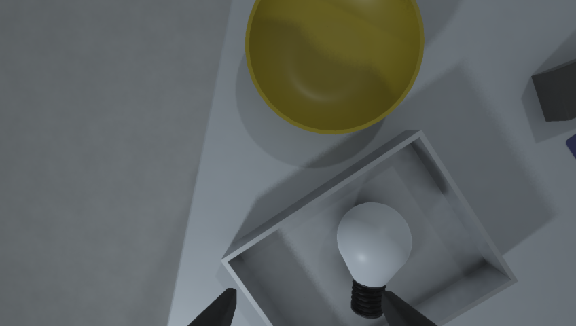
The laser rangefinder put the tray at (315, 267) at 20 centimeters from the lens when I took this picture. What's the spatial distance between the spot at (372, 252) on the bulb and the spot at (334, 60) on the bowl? 11.6 centimeters
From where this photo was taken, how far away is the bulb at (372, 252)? 15.5 centimeters
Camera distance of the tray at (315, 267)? 20 centimeters
